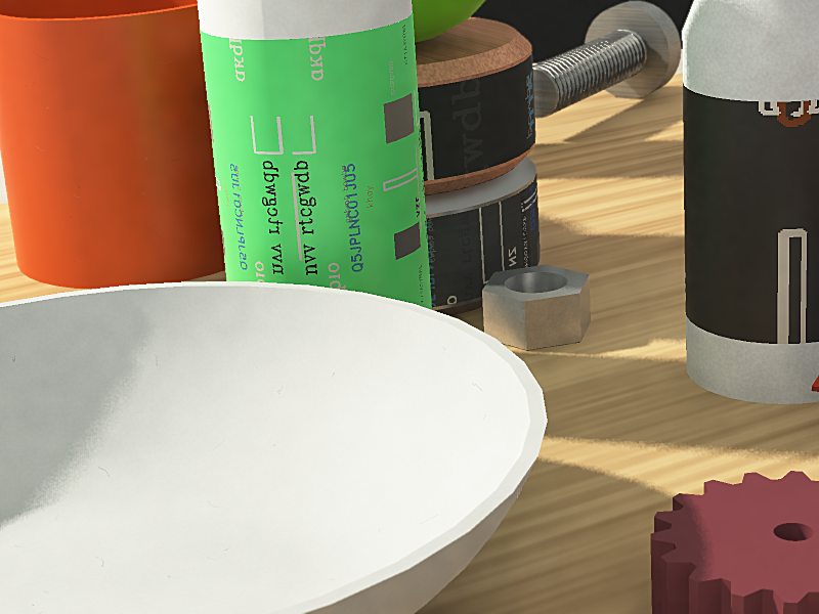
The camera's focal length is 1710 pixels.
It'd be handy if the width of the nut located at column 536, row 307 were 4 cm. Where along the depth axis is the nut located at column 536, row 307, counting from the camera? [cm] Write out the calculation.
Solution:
Actual size ≈ 2.8 cm
Opposite edges: (483, 309), (590, 306)
Apparent size = √((590 - 483)² + (309 - 306)²) = 107 px
Distance = focal length · actual size / apparent size = 1710 · 2.8 / 107 = 44.7 cm
